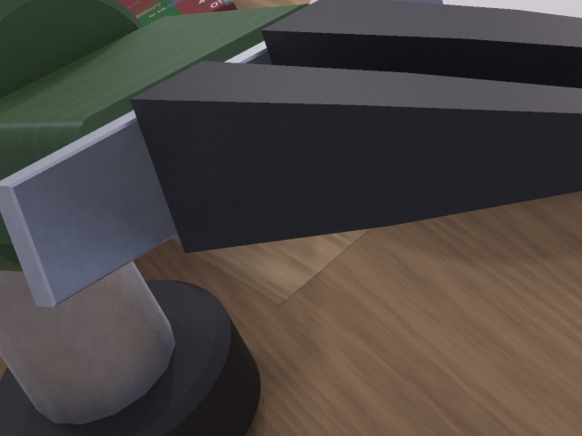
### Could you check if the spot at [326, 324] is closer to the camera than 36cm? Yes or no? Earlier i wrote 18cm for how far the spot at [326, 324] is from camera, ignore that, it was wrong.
no

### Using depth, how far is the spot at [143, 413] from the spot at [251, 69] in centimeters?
39cm

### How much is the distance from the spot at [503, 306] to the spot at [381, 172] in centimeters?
44cm

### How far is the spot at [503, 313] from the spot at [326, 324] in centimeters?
7cm

